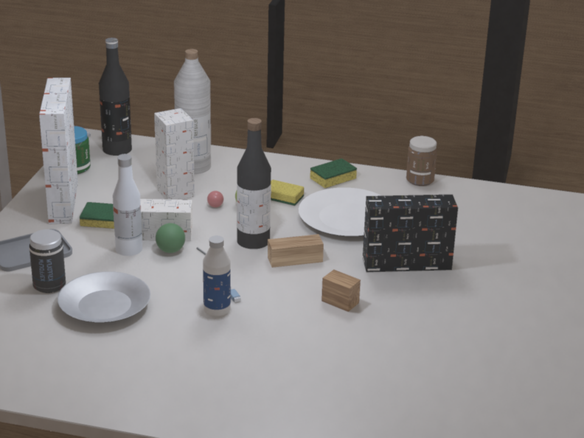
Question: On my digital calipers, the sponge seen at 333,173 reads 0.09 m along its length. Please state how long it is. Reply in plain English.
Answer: The true length of the sponge seen at 333,173, not its pixel size, is 0.09 m.

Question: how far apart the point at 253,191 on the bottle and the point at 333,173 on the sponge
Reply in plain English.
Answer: Measured in 3D, the distance from the point at 253,191 on the bottle to the point at 333,173 on the sponge is 0.31 m.

